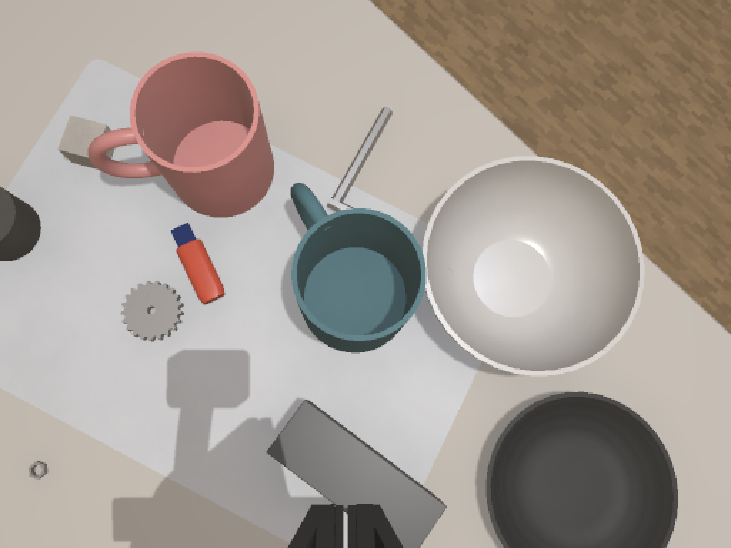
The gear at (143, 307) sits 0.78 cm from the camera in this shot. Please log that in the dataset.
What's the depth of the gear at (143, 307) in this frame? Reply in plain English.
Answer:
It looks closer to 45.6 cm, so I'd double-check that 0.78 cm.
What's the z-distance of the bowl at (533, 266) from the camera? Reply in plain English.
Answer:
47.6 cm.
